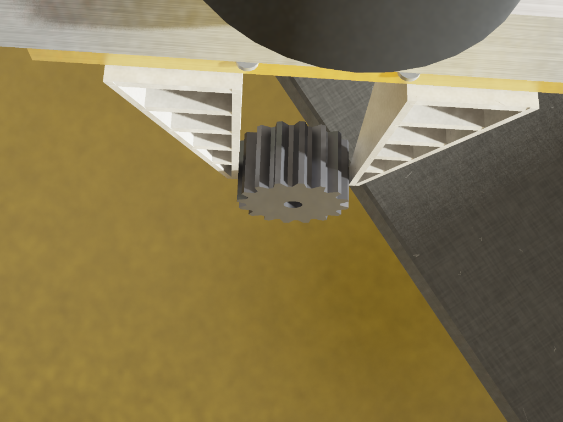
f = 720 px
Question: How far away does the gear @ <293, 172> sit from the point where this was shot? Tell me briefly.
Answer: Roughly 216 mm from the viewpoint.

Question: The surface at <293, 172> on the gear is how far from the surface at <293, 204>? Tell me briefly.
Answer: 19 mm or so.

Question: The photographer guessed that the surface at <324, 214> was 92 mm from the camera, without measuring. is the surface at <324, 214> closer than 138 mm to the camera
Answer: No

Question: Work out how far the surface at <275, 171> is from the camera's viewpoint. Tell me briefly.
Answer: 215 mm.

